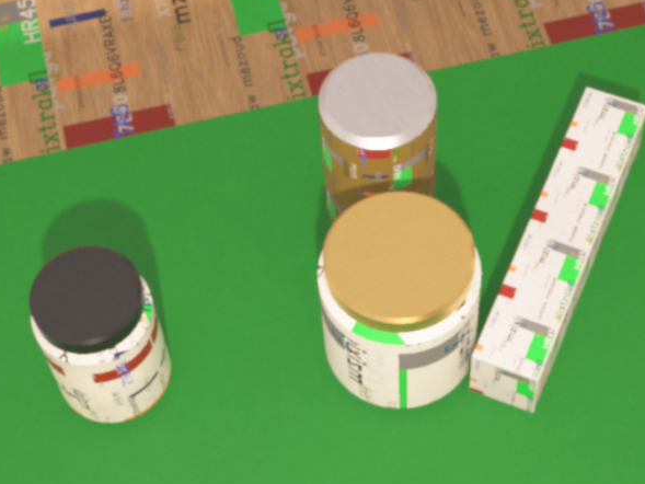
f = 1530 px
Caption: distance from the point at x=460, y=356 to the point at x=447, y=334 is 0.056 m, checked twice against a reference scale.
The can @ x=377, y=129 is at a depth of 1.077 m.
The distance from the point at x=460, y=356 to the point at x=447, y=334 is 0.056 m.
